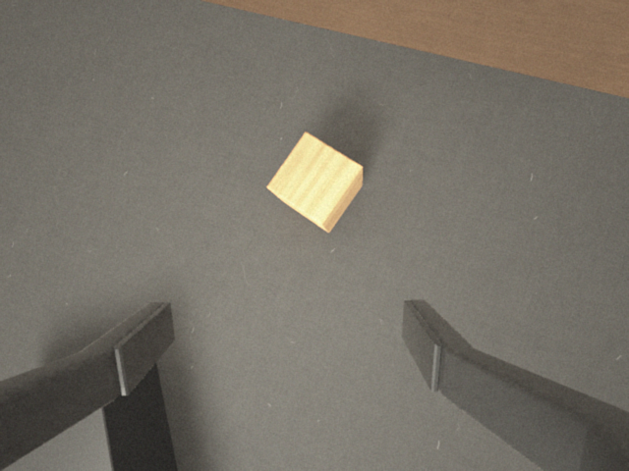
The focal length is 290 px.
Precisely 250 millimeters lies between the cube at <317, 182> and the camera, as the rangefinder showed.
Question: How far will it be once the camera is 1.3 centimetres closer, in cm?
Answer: 23.7 centimetres.

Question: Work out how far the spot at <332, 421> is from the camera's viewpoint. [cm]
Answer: 28.5 centimetres.

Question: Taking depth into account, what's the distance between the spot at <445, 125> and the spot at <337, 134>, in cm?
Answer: 11 centimetres.

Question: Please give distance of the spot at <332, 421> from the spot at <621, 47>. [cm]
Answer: 183.5 centimetres.

